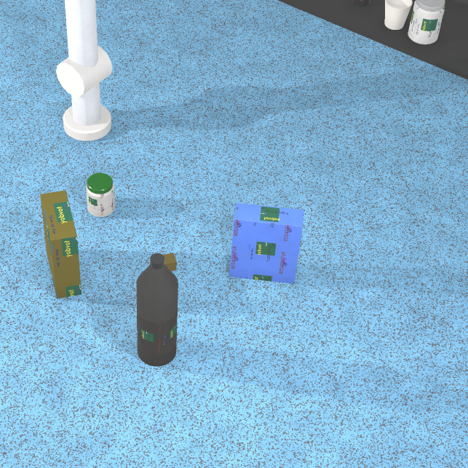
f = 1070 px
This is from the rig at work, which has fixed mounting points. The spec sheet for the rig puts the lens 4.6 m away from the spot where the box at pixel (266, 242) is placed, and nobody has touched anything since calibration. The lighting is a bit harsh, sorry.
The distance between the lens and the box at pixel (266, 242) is 4.6 m.
